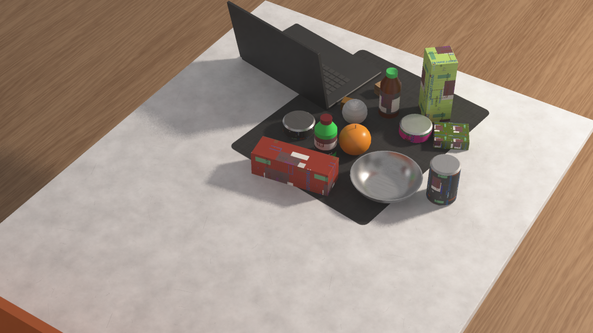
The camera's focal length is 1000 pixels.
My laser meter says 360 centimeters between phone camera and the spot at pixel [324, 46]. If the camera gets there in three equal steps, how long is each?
Going by the figure you gave, it's 120 centimeters.
